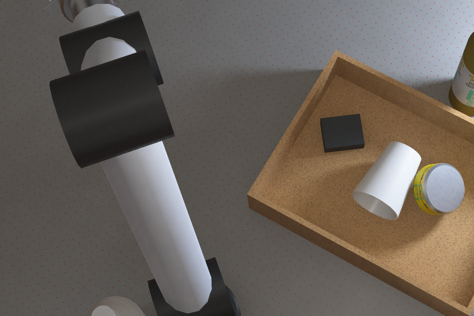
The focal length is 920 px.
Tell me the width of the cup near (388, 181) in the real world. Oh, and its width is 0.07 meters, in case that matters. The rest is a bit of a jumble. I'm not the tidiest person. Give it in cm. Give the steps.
Real span = 7.0 cm (from the question)
Answer: 7.0 cm
